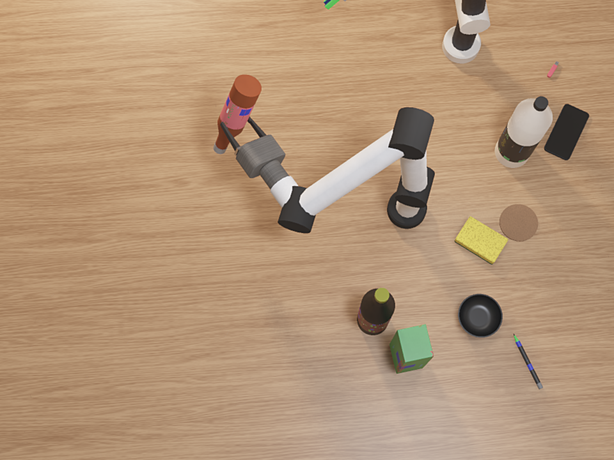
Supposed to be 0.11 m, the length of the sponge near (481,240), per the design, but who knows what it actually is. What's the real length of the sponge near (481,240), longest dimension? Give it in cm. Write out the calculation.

Depth: about 227.3 cm
Opposite edges: (461, 228), (500, 252)
Apparent size = sqrt((500 - 461)^2 + (252 - 228)^2) = 46 px
Focal length: about 930 px
Actual size = depth * apparent size / focal length = 227.3 * 46 / 930 = 11.2 cm
